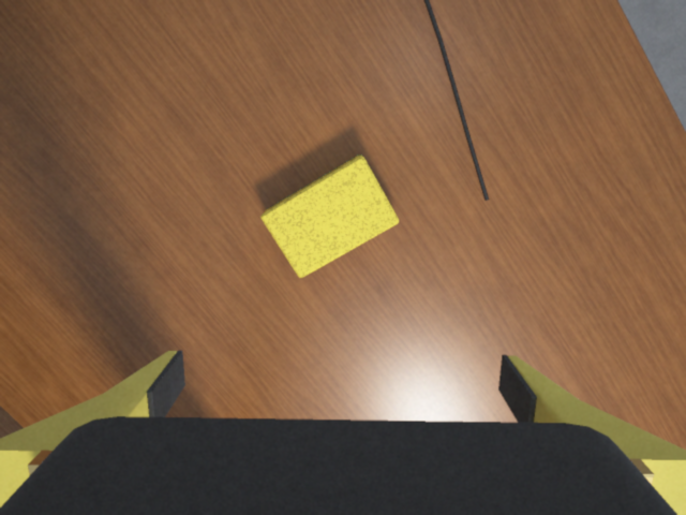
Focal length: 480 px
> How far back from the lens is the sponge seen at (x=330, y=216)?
422 millimetres
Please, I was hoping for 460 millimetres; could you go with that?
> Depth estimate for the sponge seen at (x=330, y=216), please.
422 millimetres
